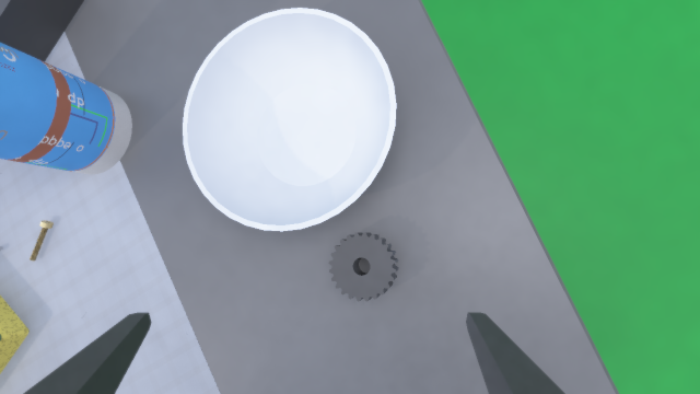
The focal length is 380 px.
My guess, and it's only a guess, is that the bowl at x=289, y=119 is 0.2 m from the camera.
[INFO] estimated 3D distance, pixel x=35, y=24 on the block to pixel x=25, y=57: 0.099 m.
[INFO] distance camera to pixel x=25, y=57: 0.215 m.
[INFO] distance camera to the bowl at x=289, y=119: 0.244 m.
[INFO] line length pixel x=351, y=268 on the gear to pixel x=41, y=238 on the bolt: 0.239 m.
